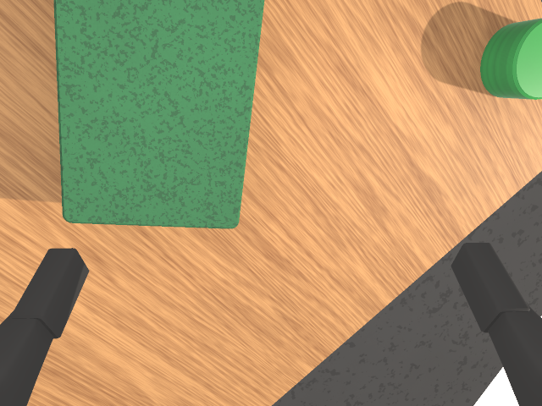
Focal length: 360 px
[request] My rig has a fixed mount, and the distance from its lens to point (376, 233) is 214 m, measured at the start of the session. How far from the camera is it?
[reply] 214 m can't be right. It looks like about 214 millimetres.
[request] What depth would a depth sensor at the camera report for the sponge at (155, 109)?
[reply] roughly 140 millimetres
